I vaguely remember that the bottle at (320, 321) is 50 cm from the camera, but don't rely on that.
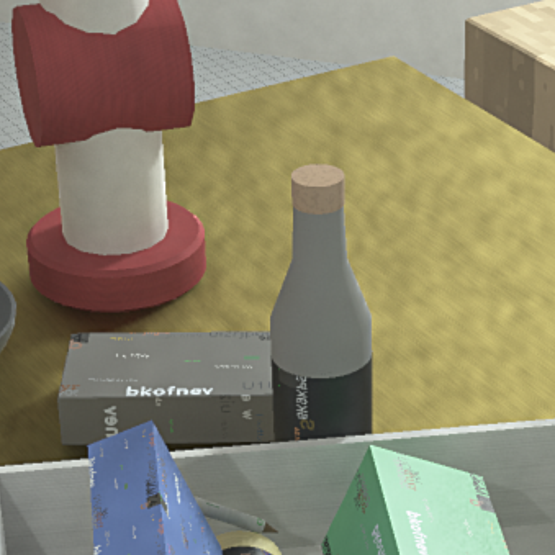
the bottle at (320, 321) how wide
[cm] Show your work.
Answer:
Depth ≈ 118.7 cm
Edges: (276, 304), (364, 302)
Apparent size = √((364 − 276)² + (304 − 302)²) = 88 px
Focal length ≈ 2040 px
Physical size = depth × apparent size ÷ focal length = 118.7 × 88 ÷ 2040 = 5.1 cm
